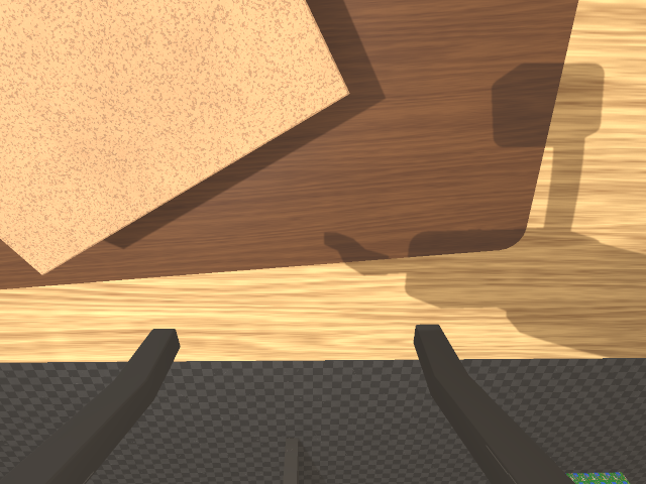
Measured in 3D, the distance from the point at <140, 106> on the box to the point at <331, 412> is 1436 millimetres.
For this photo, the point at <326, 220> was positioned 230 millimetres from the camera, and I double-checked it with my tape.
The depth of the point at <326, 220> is 230 millimetres.
